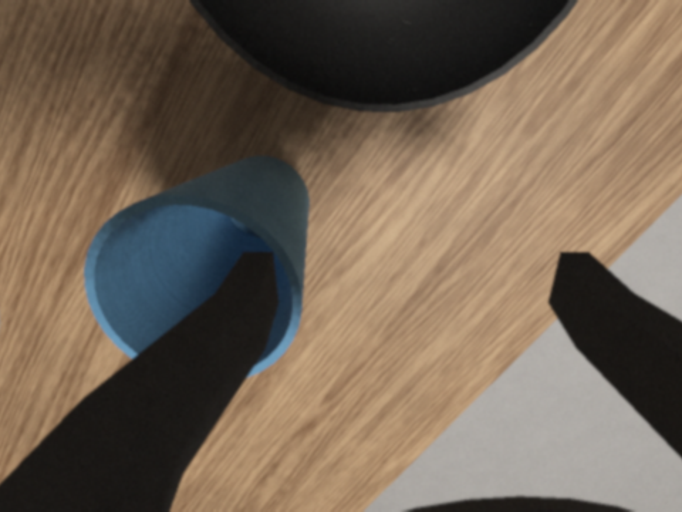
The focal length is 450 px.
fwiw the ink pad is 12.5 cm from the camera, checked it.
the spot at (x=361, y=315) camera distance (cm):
26.8
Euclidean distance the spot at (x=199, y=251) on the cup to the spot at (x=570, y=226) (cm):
19.3
